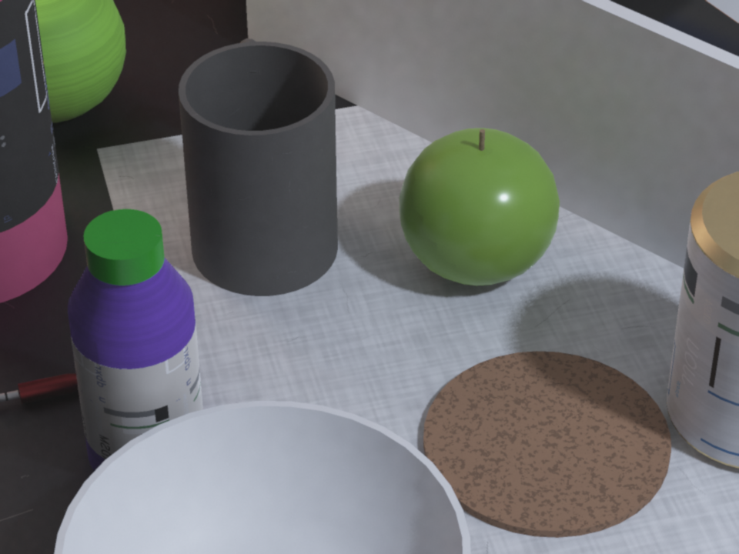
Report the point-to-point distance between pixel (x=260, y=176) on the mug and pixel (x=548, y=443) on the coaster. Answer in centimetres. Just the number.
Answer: 16.9
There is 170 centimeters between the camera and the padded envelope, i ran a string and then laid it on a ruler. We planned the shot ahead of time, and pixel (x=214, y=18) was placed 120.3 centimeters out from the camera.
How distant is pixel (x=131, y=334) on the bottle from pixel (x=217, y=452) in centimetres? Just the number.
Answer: 7.1
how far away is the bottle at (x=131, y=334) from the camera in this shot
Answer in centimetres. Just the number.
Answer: 86.3
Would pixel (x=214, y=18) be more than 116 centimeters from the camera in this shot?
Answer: Yes
